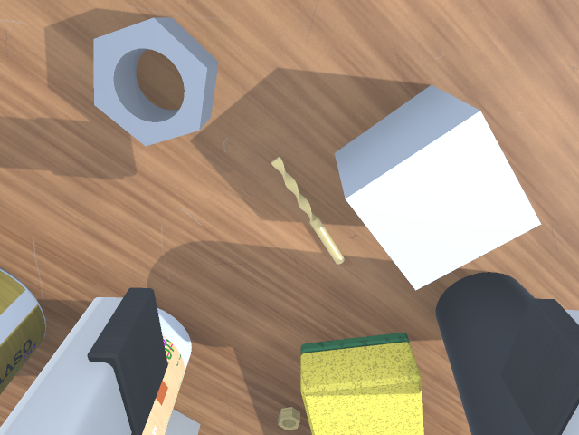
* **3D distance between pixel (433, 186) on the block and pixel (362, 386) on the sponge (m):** 0.116
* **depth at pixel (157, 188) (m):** 0.174
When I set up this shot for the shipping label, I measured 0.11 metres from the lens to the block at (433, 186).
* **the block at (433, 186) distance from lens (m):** 0.11
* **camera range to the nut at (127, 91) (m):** 0.131
